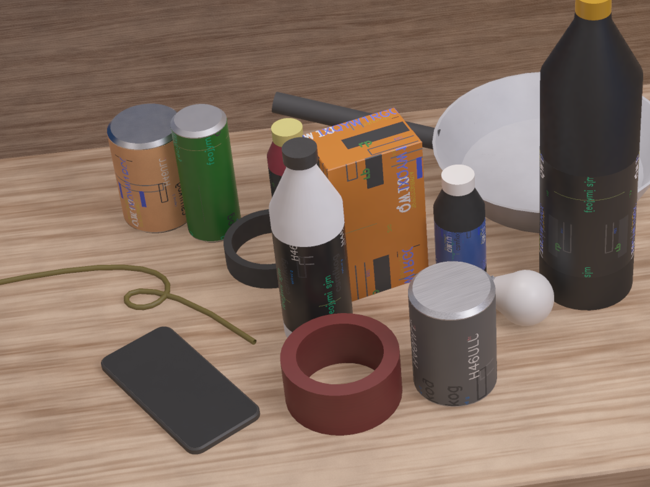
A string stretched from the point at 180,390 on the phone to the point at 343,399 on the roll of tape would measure 0.5 ft.
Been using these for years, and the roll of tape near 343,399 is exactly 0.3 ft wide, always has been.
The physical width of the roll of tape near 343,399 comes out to 0.3 ft.
